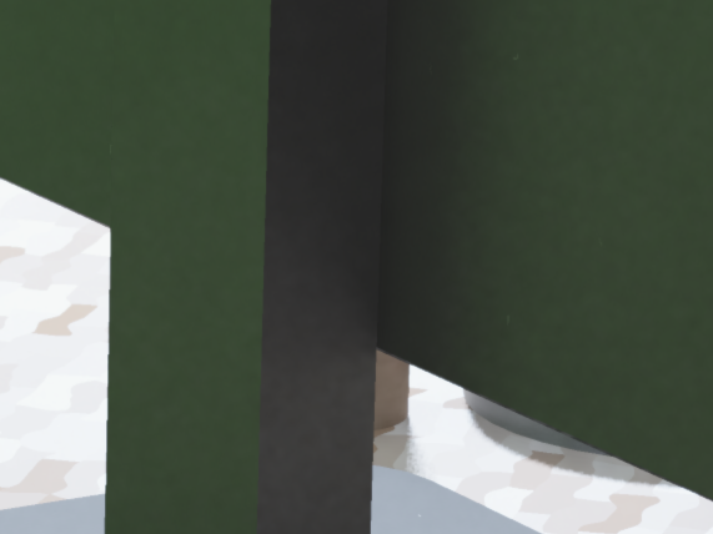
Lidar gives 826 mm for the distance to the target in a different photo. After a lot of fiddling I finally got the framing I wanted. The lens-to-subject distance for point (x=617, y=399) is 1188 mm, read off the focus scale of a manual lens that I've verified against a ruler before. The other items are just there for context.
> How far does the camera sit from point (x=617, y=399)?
1188 mm
